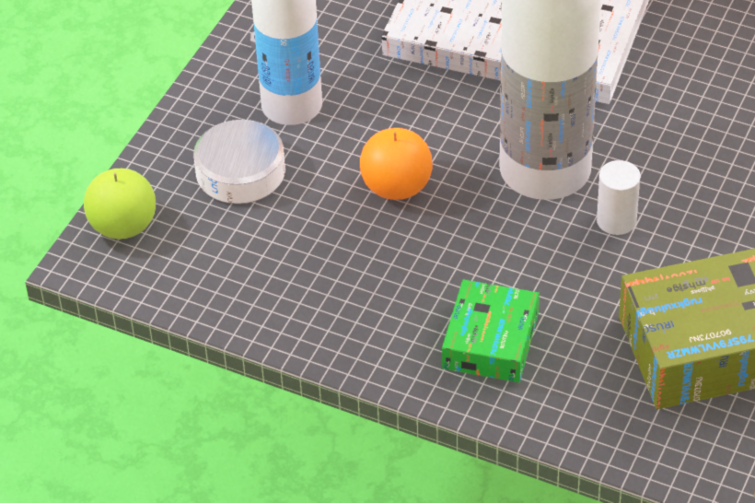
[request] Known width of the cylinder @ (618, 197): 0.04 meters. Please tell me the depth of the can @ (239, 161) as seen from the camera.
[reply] about 2.45 meters
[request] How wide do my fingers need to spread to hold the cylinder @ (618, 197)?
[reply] 0.04 meters
